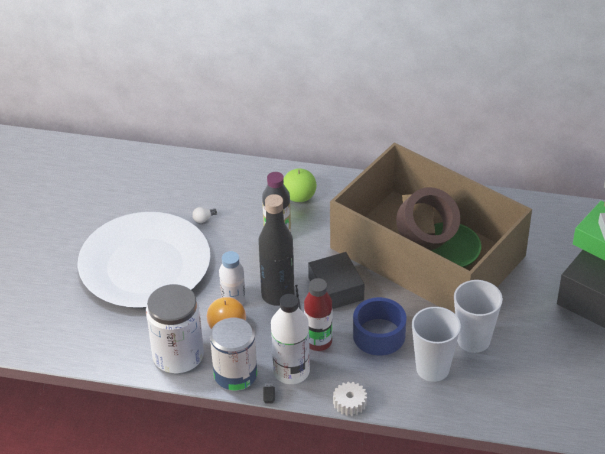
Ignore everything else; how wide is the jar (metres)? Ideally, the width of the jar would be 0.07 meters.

0.09

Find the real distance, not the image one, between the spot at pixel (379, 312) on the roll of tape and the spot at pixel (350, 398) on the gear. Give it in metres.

0.2

